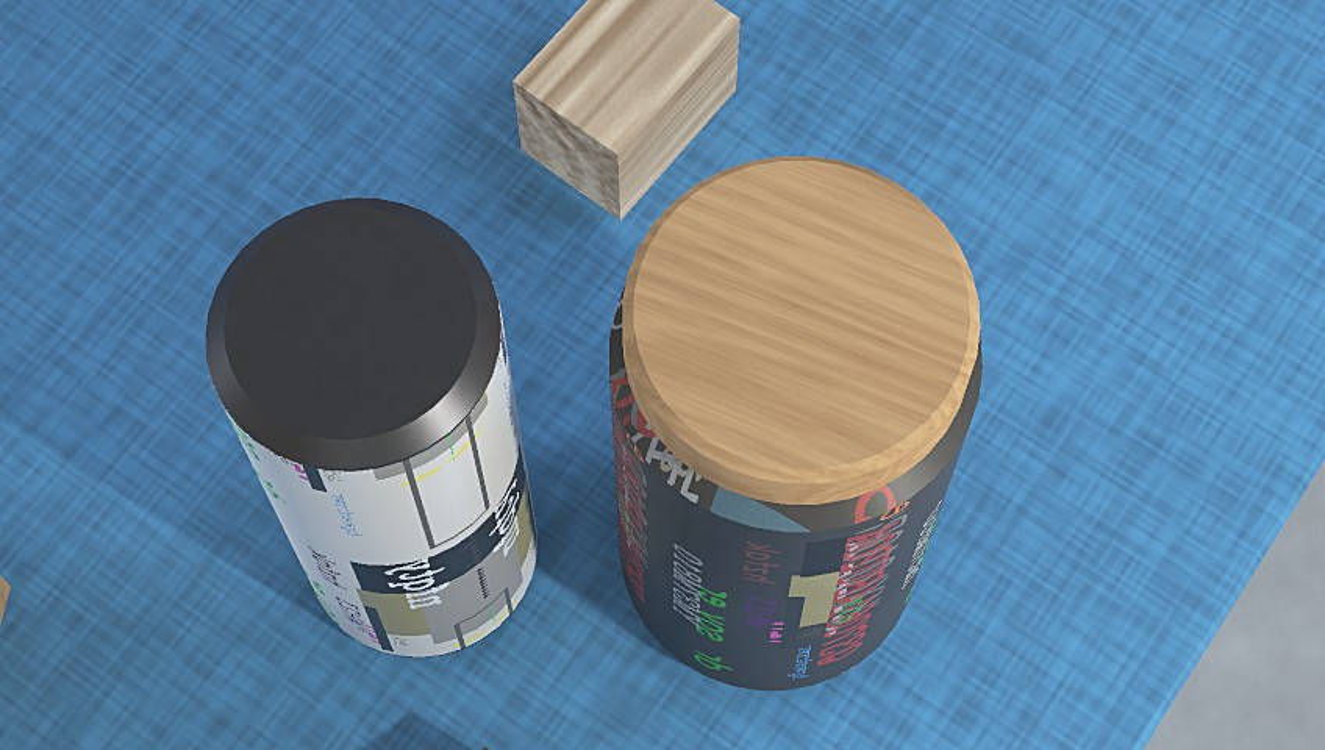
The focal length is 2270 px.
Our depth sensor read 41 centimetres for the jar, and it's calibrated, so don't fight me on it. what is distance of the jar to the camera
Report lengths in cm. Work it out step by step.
Distance ≈ 41.0 cm (from the question)
No estimate is needed, so the answer is 41.0 cm.
